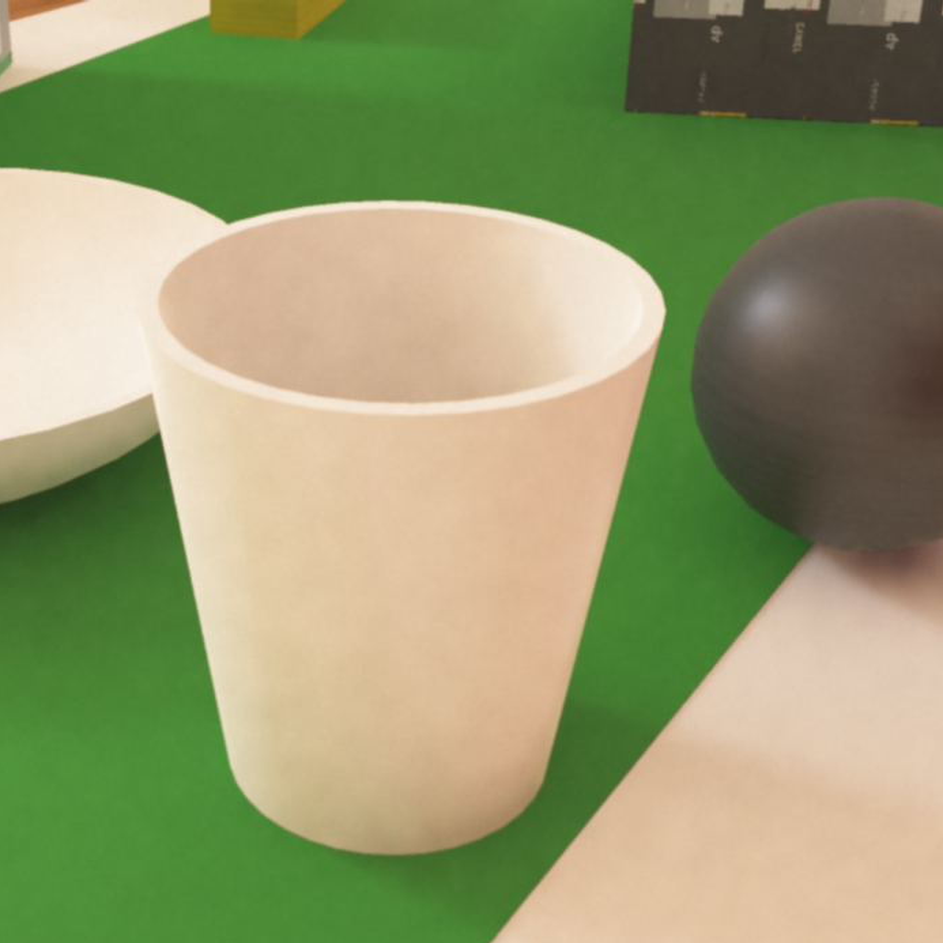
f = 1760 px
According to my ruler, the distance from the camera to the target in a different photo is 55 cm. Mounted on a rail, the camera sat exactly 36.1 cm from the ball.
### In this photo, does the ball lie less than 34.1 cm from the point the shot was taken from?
Nope.

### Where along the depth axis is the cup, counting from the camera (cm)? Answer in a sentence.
The camera is 27.3 cm from the cup.

